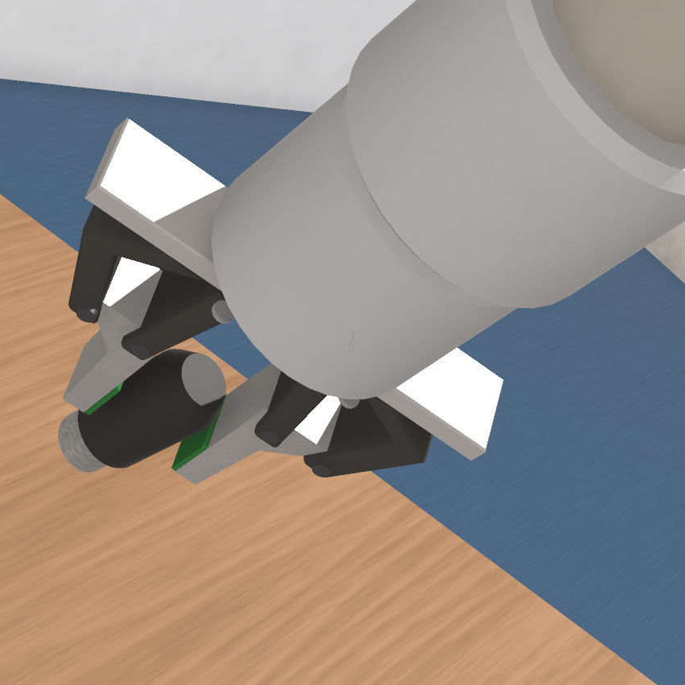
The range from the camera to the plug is 52 cm.
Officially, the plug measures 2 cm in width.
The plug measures 2 cm across.
